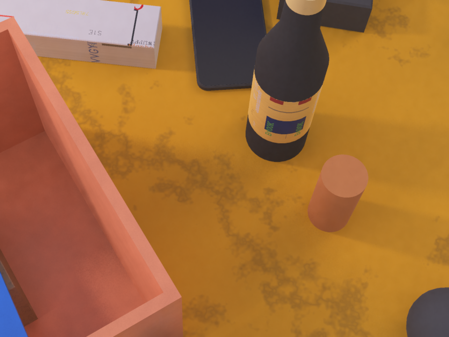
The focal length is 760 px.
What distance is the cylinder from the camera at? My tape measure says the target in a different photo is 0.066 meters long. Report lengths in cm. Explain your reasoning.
Physical size ≈ 3.8 cm
Opposite edges: (315, 185), (357, 201)
Size in pixels = sqrt((357 - 315)^2 + (201 - 185)^2) = 45 px
Distance = focal length * physical size / size in pixels = 760 * 3.8 / 45 = 64.2 cm
